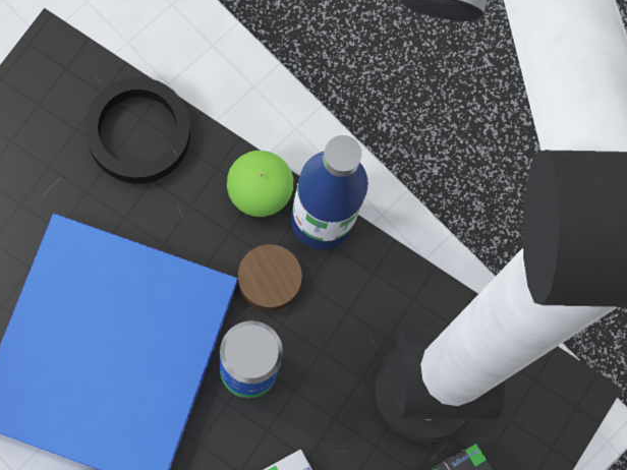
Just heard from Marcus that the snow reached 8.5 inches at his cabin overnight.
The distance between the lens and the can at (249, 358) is 43.9 inches.
